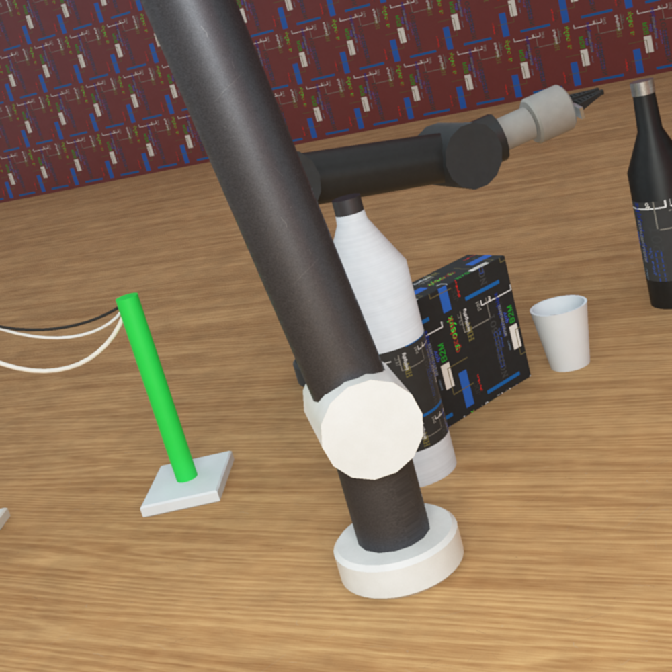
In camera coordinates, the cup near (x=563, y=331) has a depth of 1301 mm.
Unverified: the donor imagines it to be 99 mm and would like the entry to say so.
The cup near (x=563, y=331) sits 1301 mm from the camera.
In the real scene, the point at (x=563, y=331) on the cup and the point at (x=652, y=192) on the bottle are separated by 240 mm, point to point.
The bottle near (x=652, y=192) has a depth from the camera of 1386 mm.
